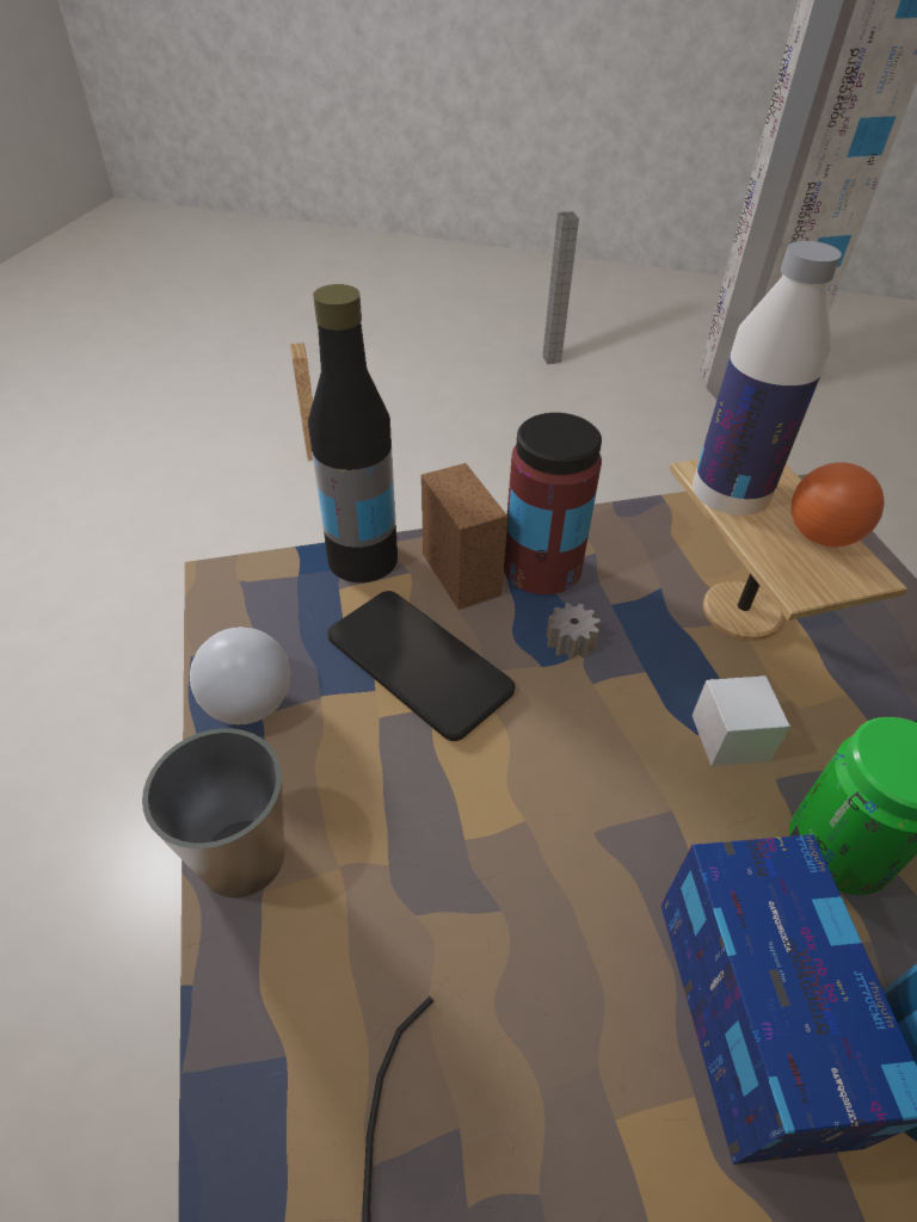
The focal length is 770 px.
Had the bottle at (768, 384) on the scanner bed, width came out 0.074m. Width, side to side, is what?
0.074m
